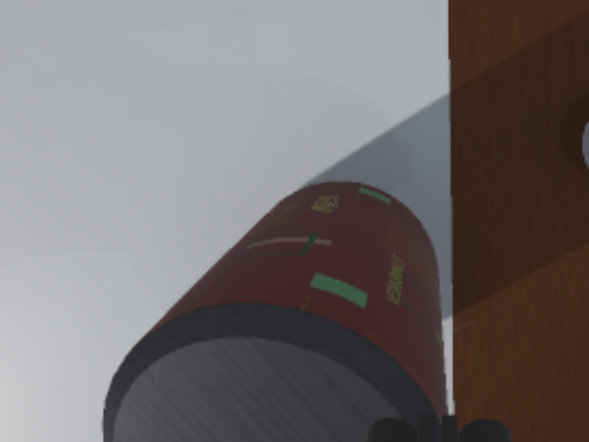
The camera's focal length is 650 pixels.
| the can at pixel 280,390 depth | 0.103 meters |
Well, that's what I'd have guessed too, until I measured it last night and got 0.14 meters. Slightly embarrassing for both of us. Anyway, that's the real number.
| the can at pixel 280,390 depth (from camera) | 0.14 meters |
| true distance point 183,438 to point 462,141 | 0.188 meters |
